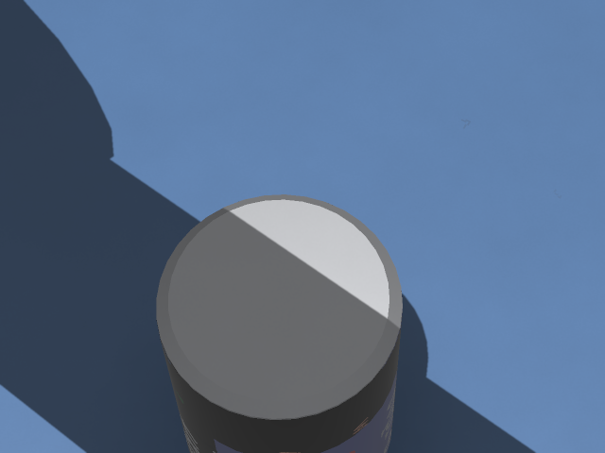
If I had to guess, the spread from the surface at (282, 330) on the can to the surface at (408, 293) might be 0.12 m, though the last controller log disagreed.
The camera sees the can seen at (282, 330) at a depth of 0.45 m.
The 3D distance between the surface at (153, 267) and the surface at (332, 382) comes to 0.16 m.
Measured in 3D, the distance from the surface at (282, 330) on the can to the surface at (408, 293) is 0.13 m.
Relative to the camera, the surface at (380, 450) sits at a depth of 0.53 m.
